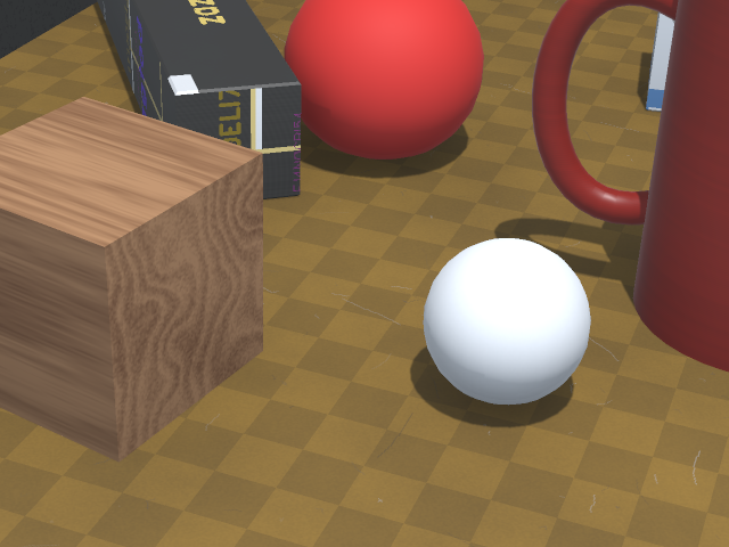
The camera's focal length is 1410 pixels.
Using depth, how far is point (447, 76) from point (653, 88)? 11 centimetres
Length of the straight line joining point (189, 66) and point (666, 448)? 19.9 centimetres
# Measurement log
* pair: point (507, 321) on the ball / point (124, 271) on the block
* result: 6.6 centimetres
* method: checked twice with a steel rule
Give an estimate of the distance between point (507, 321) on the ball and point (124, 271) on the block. 6.6 centimetres
